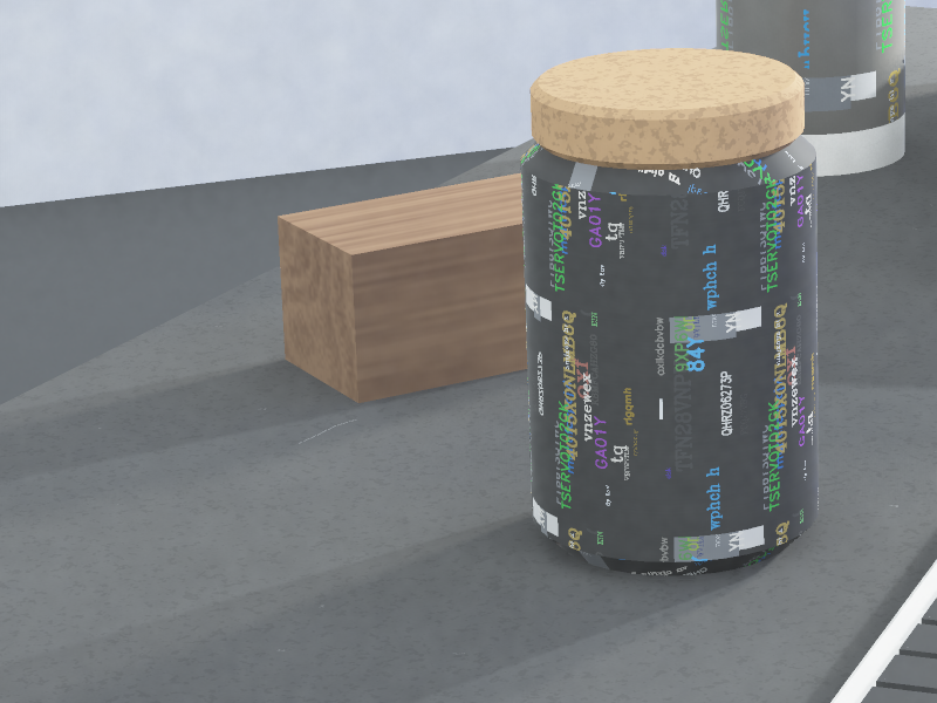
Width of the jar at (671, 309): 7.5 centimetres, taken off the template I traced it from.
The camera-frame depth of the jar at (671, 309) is 91.1 centimetres.
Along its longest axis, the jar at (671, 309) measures 13.9 centimetres.
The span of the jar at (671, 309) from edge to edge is 7.5 centimetres.
